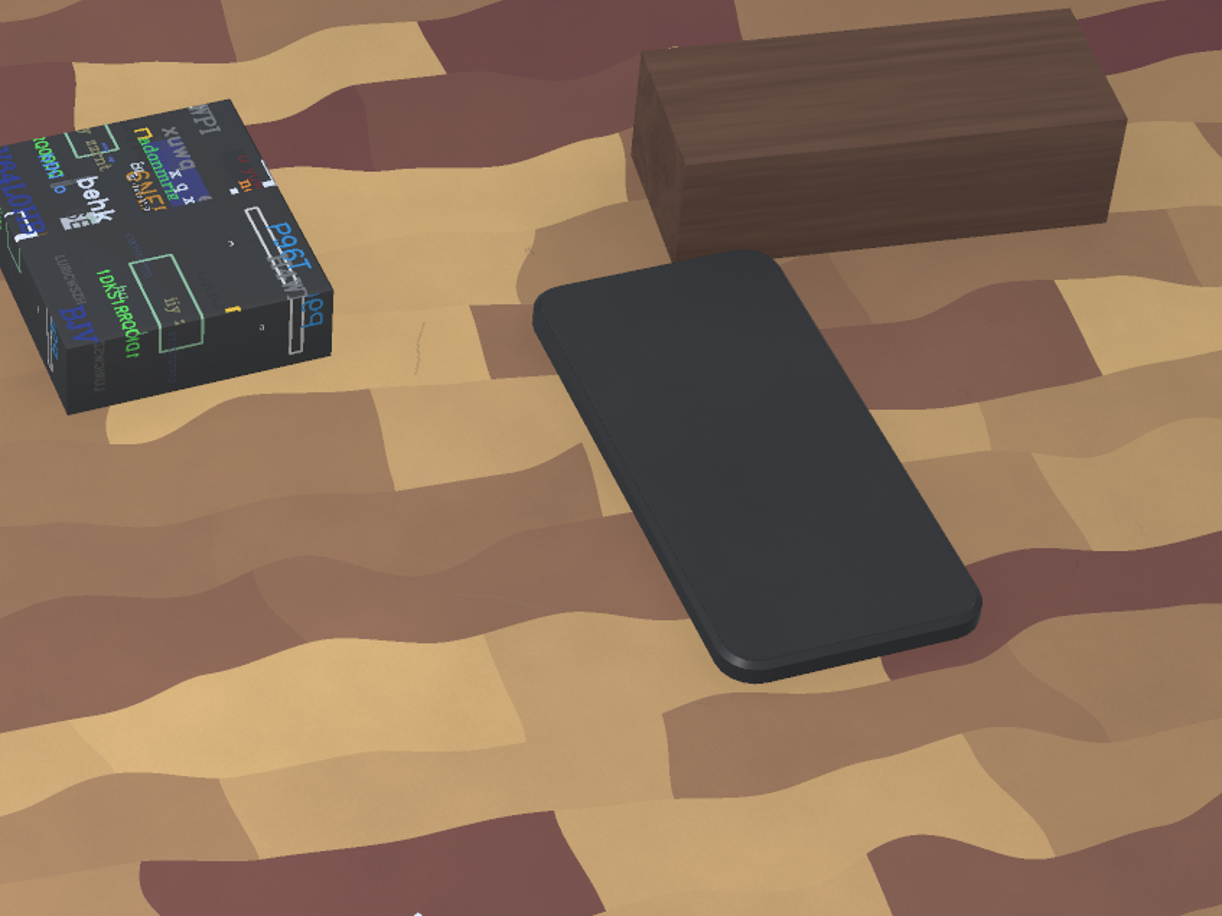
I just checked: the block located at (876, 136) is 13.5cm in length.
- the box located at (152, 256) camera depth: 108.8cm
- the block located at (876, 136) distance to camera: 111.2cm
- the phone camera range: 105.8cm
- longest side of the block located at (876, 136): 13.5cm
